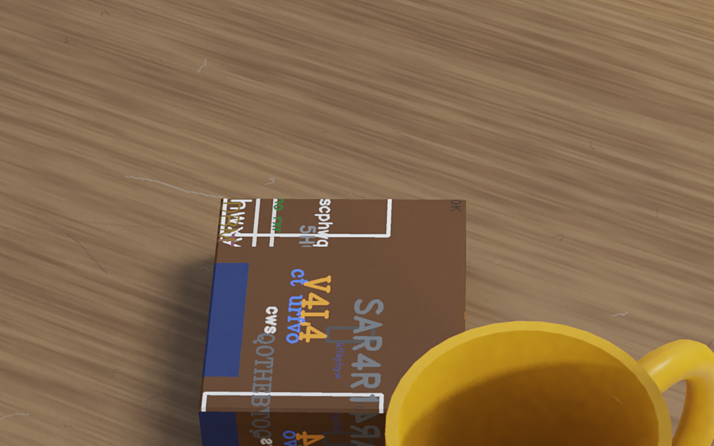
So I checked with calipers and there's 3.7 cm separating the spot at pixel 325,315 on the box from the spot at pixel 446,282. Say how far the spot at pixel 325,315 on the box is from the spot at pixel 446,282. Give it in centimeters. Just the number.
3.7
